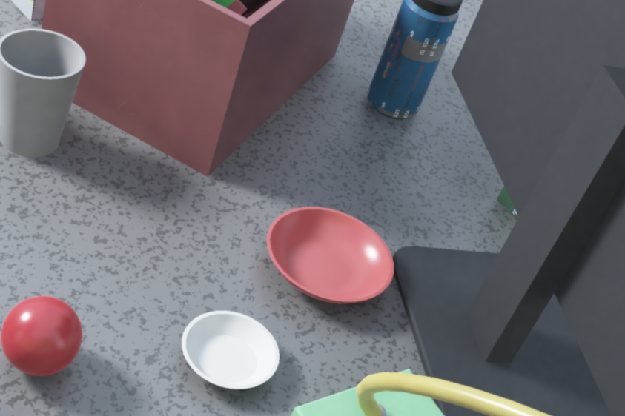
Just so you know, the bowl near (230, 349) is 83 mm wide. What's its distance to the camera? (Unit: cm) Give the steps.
Physical size = 8.3 cm, as given
Edges: (186, 327), (273, 371)
Size in the image = √((273 − 186)² + (371 − 327)²) = 97 px
Focal length ≈ 1020 px
Depth = focal length × physical size ÷ size in the image = 1020 × 8.3 ÷ 97 = 87.3 cm
